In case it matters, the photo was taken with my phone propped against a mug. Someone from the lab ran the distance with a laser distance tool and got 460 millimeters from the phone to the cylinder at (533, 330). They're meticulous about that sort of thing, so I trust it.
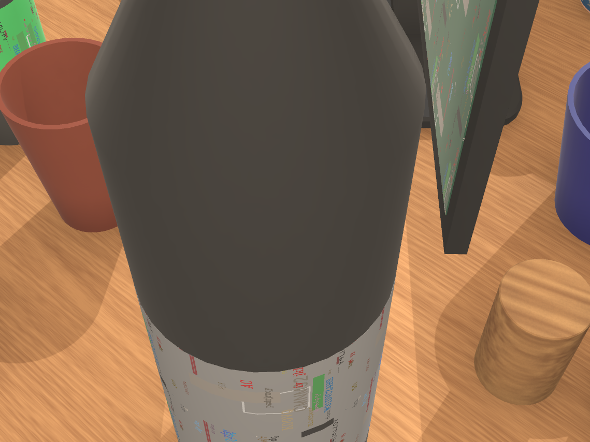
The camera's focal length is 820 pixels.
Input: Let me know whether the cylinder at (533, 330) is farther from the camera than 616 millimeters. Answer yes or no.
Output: no
